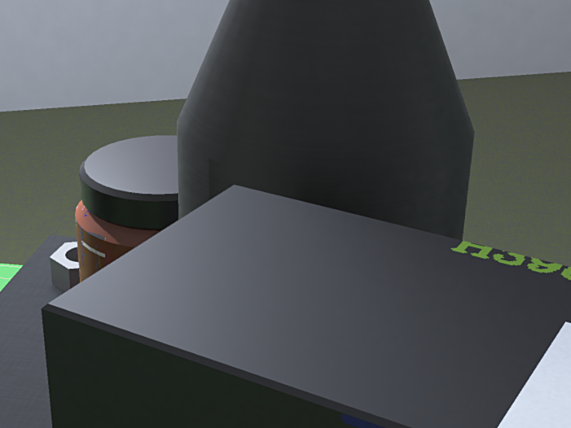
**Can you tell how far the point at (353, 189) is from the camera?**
0.235 meters

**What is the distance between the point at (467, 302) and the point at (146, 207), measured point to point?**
0.226 meters

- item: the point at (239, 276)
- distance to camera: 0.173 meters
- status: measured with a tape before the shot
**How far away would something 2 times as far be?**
0.346 meters

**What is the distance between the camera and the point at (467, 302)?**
0.167 meters

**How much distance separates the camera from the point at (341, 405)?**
0.14 meters

